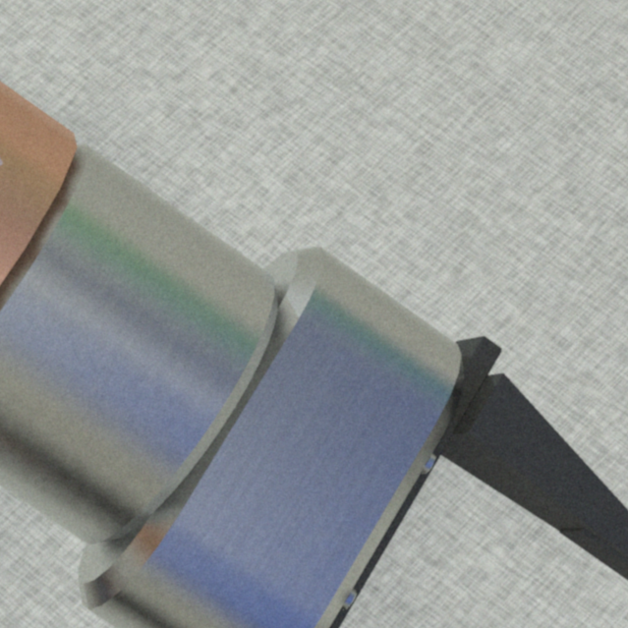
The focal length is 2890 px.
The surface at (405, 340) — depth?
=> The camera is separated from the surface at (405, 340) by 0.615m.
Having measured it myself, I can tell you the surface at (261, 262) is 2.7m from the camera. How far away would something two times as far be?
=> That comes to 5.4m.
